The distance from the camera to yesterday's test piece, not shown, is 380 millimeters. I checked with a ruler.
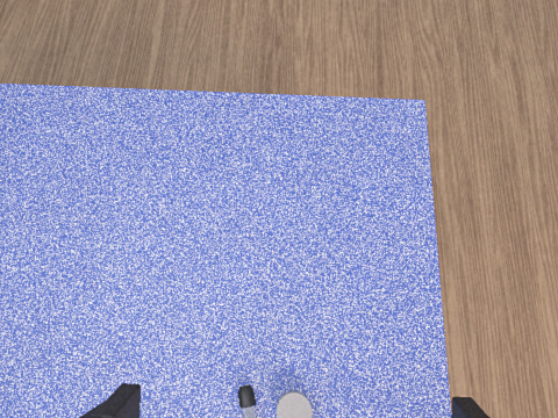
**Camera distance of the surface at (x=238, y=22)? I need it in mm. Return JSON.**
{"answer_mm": 1623}

